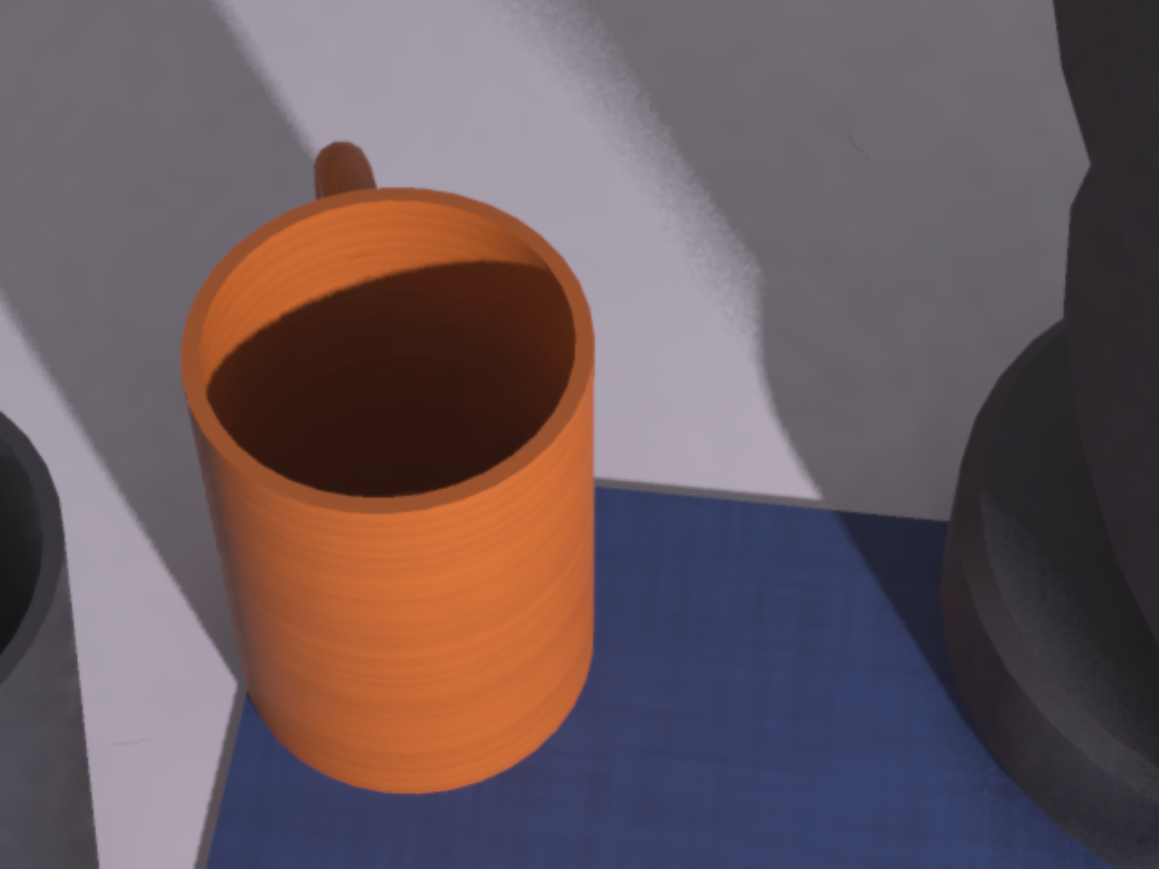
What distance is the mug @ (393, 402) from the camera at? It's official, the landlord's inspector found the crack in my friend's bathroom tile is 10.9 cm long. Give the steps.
Real span ≈ 11.1 cm
Edges: (387, 188), (387, 792)
Span in the image = 792 - 188 = 604 px
Focal length ≈ 2520 px
Distance = focal length * real span / span in the image = 2520 * 11.1 / 604 = 46.3 cm
